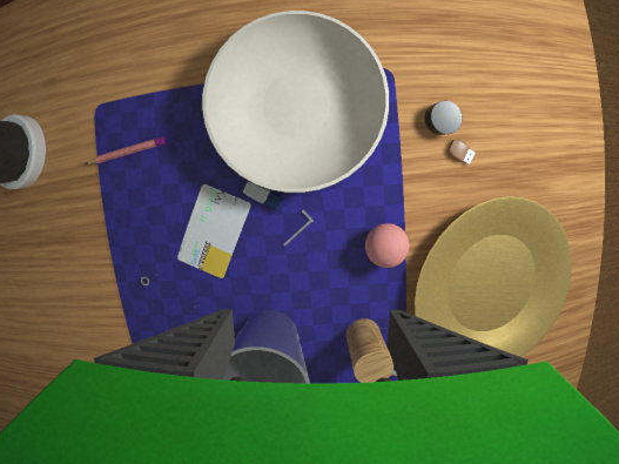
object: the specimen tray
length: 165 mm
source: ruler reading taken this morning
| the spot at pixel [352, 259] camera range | 370 mm |
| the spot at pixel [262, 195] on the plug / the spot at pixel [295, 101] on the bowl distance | 96 mm |
